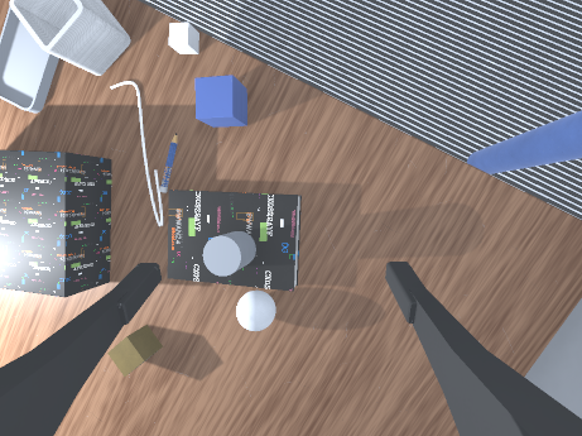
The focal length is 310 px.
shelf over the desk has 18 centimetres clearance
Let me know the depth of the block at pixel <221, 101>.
around 41 centimetres
